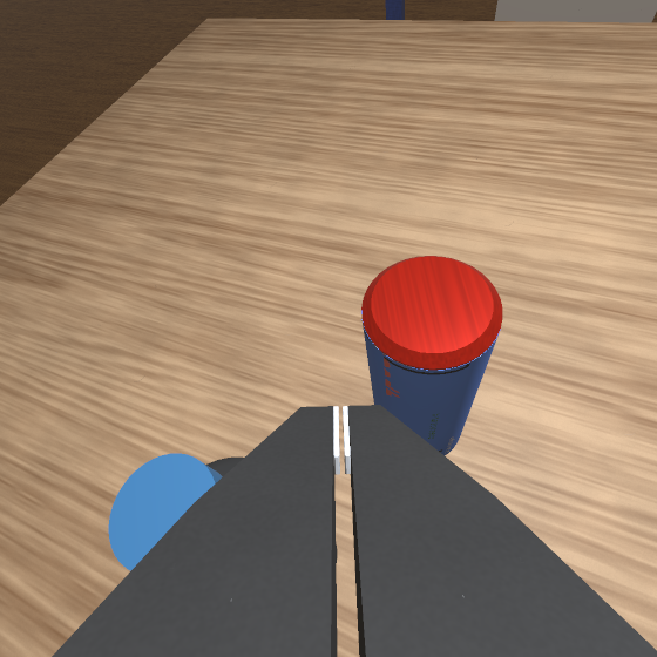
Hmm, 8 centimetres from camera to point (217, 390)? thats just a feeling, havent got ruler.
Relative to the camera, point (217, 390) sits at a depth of 30.2 centimetres.
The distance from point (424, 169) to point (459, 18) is 235.8 centimetres.
